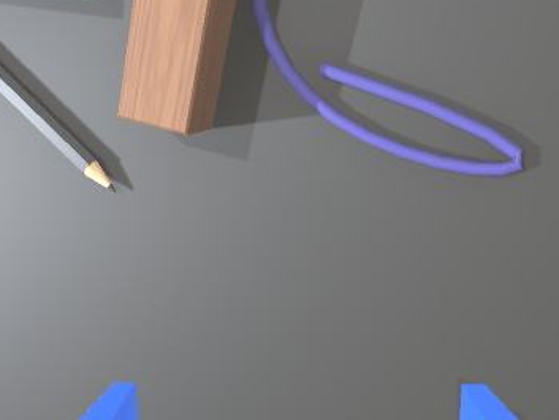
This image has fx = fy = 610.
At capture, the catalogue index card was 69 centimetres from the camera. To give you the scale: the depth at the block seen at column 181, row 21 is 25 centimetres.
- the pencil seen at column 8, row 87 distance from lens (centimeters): 30
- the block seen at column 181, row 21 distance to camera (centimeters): 25
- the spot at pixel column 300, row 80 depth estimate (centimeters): 28.1
